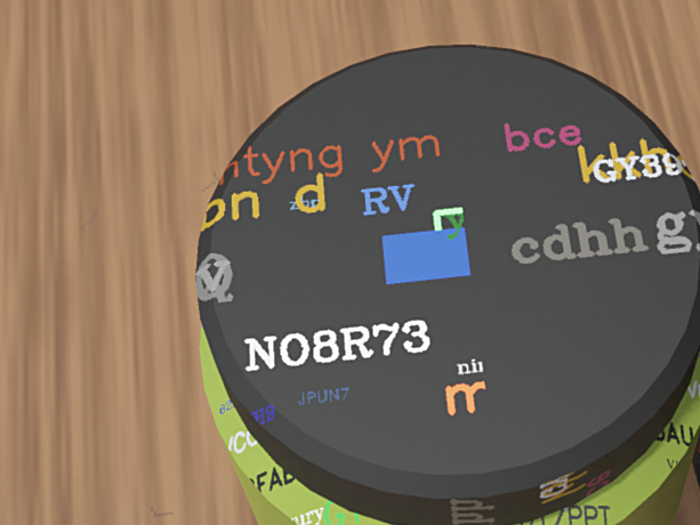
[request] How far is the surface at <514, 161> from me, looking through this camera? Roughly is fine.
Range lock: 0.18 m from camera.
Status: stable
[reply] The stated value is 0.18 m.
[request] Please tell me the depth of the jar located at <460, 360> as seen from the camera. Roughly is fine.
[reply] The depth is 0.17 m.
